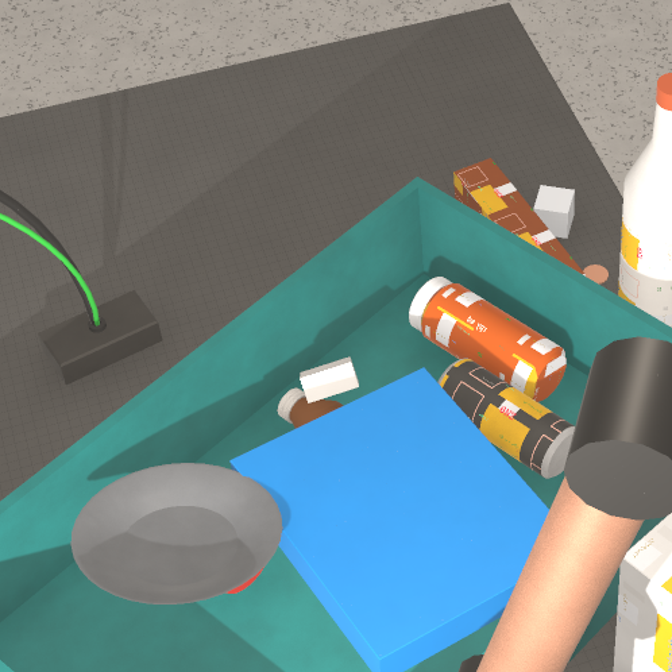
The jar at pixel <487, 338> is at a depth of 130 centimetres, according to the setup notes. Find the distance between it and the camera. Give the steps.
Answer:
Distance ≈ 130.0 cm (from the question)
Answer: 130.0 cm
